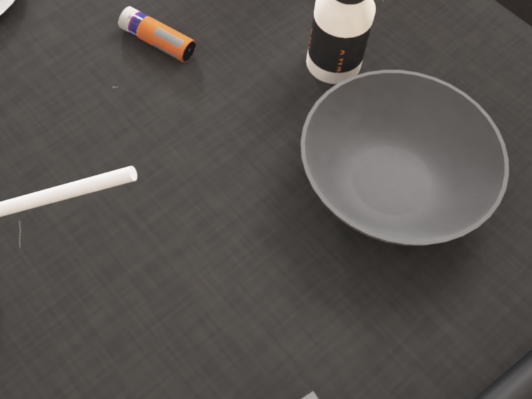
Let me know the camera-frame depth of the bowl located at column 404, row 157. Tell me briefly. 570 mm or so.
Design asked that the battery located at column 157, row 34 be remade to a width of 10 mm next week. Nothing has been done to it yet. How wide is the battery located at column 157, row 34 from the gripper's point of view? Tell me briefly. 21 mm
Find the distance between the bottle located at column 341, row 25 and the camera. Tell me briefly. That's 553 mm.
